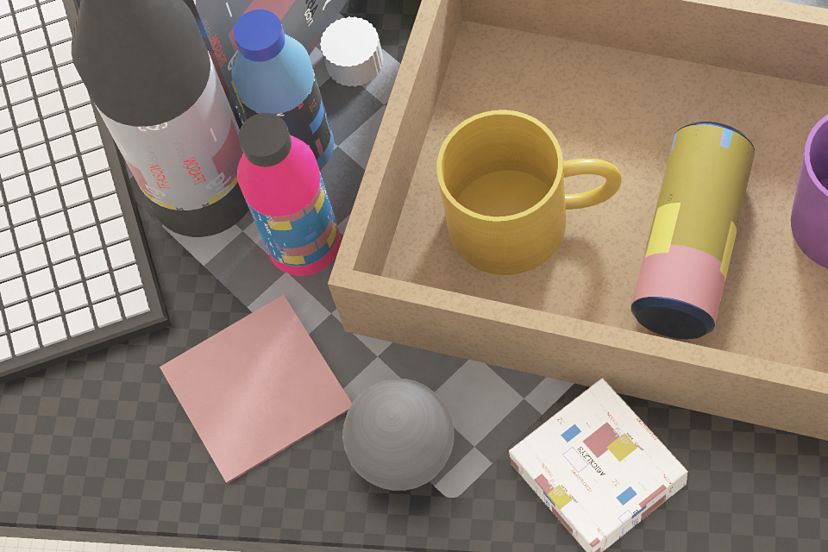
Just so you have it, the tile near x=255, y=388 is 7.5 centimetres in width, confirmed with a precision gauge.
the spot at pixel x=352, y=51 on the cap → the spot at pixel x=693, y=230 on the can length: 22.3 centimetres
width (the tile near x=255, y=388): 7.5 centimetres
